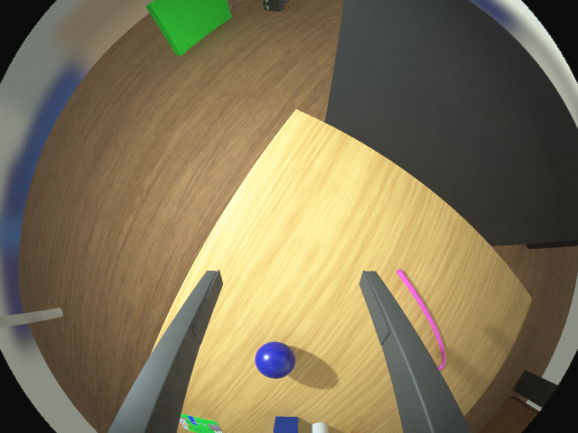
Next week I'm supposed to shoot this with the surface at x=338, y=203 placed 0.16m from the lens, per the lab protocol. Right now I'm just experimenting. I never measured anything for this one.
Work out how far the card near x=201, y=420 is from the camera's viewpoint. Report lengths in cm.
17.4
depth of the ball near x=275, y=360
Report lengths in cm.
15.4
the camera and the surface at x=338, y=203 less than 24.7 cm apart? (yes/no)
Yes
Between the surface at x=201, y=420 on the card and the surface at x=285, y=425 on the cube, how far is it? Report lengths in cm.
15.1
